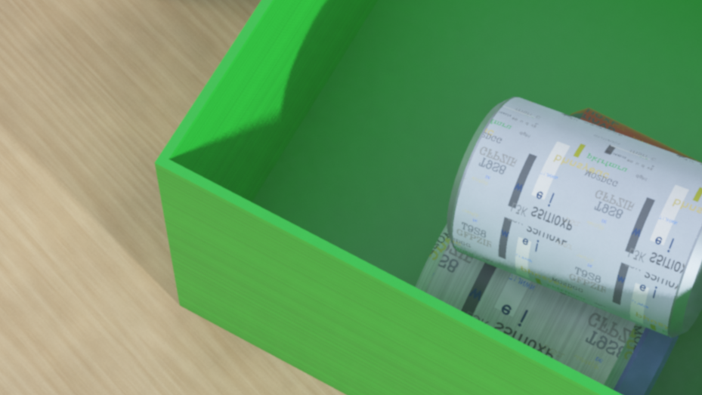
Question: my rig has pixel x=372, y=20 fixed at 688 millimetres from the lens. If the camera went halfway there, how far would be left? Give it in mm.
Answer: 344 millimetres

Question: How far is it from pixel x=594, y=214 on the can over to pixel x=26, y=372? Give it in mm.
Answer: ~231 millimetres

